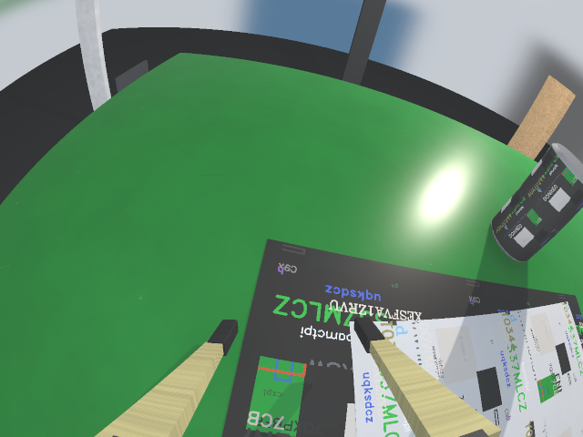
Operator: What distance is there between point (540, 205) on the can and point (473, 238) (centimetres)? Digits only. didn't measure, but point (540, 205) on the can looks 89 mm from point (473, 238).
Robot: 8
